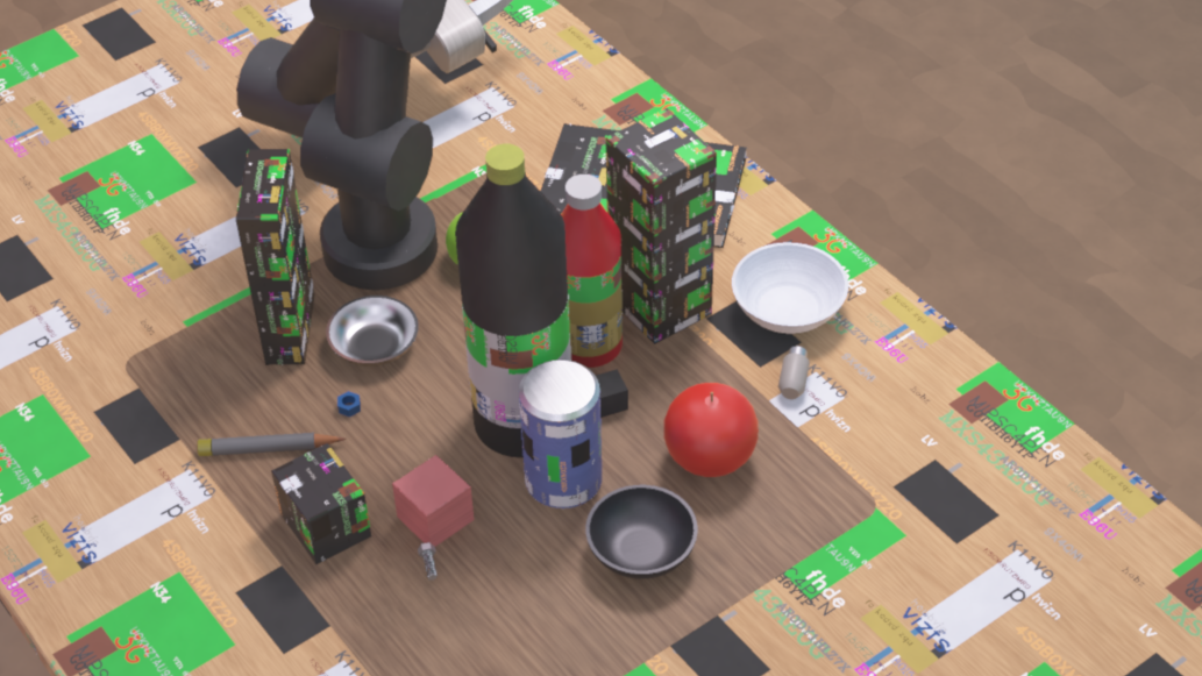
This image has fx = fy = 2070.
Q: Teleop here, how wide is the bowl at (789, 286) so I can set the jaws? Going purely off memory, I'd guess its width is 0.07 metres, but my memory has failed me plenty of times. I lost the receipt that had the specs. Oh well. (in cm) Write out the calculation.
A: Distance: about 188.9 cm
Endpoints: (733, 287), (847, 287)
Apparent span = 847 - 733 = 114 px
Real span = distance * apparent span / focal length = 188.9 * 114 / 2070 = 10.4 cm
